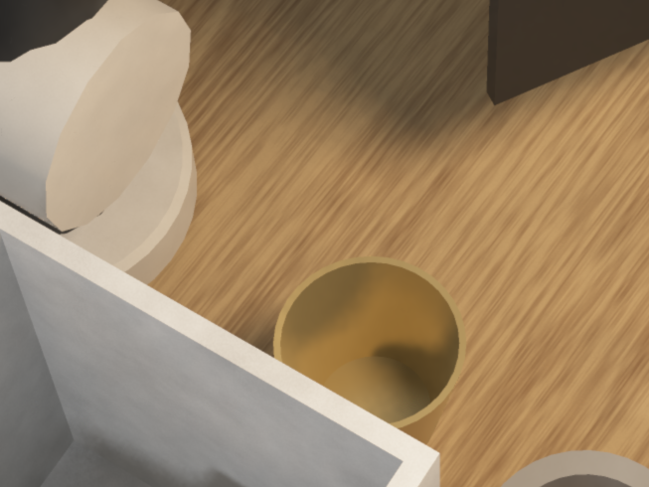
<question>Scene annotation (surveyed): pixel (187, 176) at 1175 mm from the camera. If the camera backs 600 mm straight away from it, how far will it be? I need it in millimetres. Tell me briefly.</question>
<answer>That would be 1775 mm.</answer>
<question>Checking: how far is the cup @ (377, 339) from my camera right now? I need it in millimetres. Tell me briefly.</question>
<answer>Seen from the camera, the cup @ (377, 339) lies at a depth of 1149 mm.</answer>
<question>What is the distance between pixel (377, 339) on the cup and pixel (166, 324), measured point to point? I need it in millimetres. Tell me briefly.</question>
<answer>As the crow flies, pixel (377, 339) on the cup to pixel (166, 324) is 231 mm.</answer>
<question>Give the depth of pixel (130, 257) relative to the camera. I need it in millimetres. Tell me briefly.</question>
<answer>Seen from the camera, pixel (130, 257) lies at a depth of 1156 mm.</answer>
